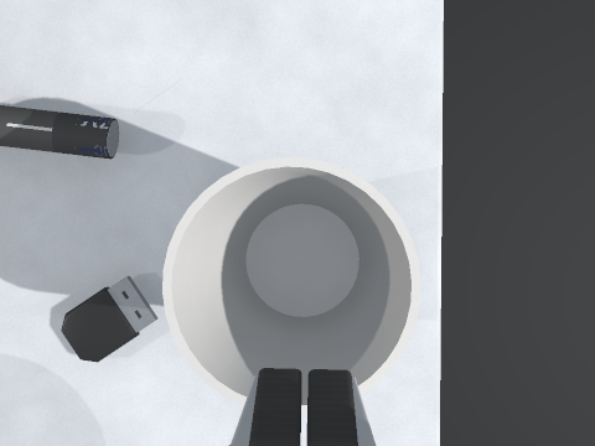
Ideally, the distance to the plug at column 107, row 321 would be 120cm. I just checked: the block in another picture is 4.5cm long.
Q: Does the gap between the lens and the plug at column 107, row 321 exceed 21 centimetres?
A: yep
